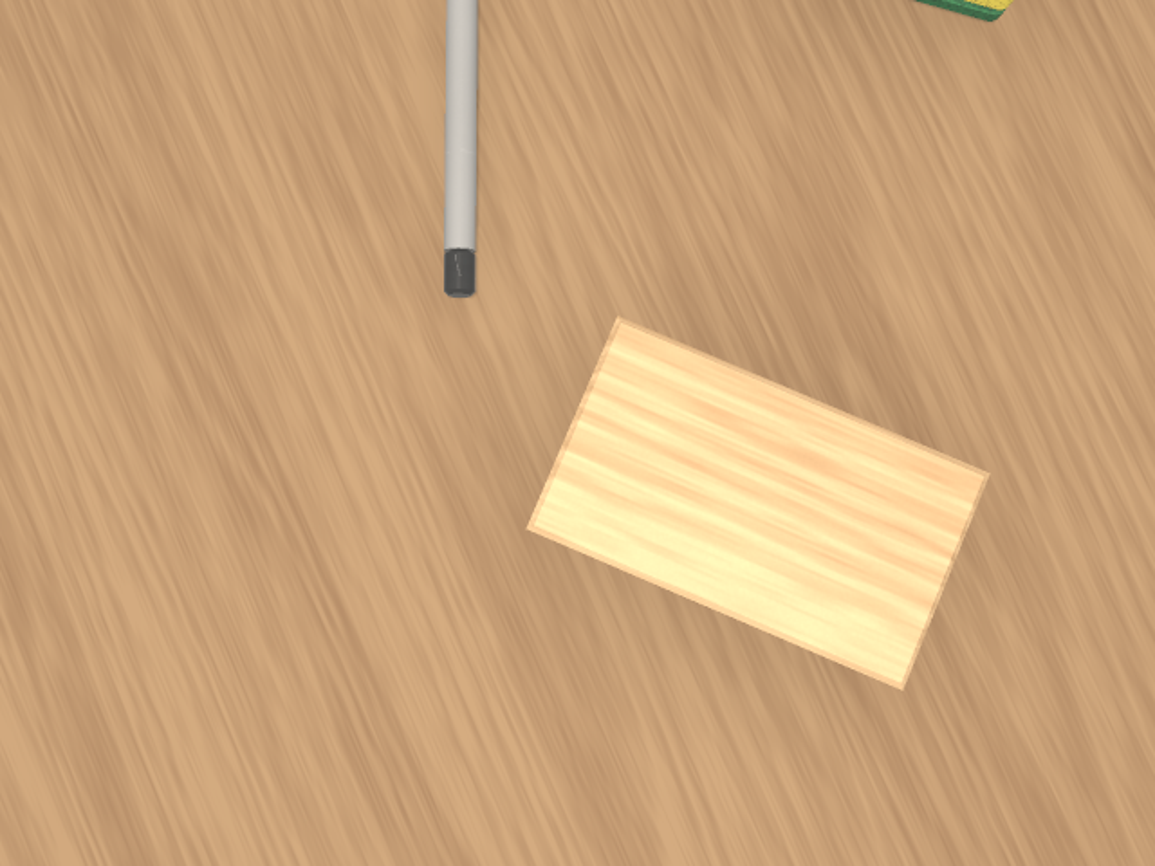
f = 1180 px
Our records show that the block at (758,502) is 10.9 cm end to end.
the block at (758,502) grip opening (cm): 6.3
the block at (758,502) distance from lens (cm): 32
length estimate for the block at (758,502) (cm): 10.9
